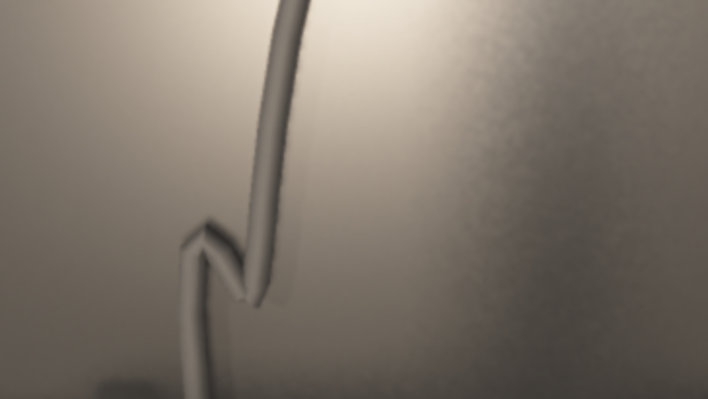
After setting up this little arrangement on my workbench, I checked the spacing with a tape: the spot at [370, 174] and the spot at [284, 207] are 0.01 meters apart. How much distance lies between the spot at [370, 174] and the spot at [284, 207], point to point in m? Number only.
0.01
